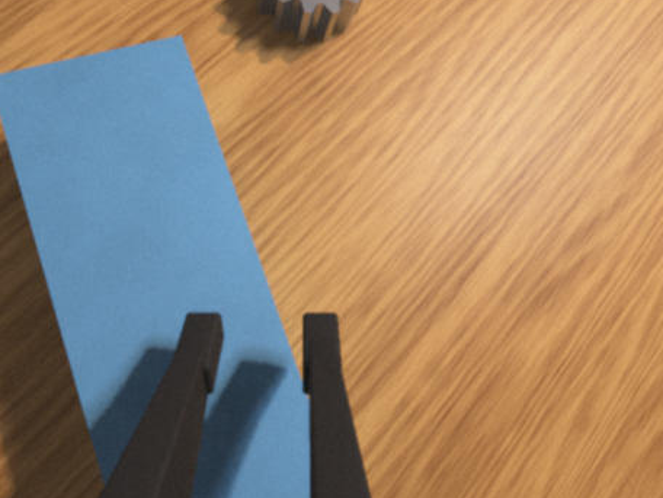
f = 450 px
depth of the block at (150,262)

12.7 centimetres

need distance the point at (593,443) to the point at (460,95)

15.3 centimetres

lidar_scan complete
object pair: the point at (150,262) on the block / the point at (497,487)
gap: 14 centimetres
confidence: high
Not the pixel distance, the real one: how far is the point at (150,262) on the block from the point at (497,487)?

14 centimetres

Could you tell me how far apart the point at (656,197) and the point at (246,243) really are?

18 centimetres

